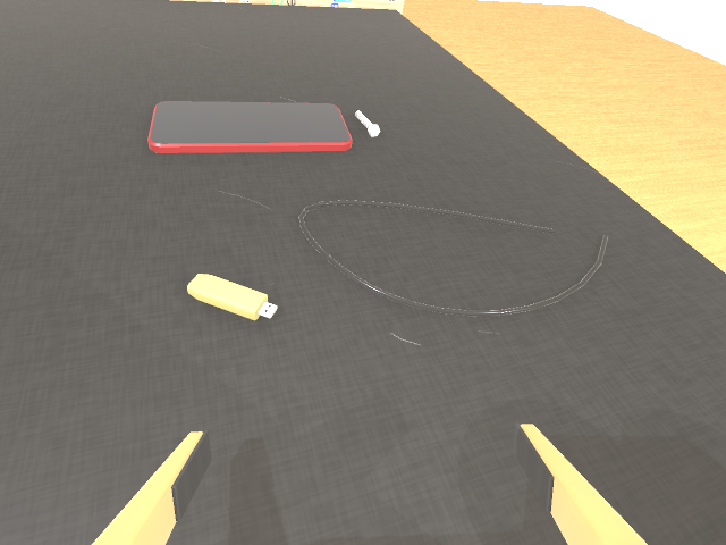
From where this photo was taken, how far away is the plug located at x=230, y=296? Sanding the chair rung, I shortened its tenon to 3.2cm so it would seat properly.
~21.8cm
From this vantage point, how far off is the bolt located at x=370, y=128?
~36.8cm
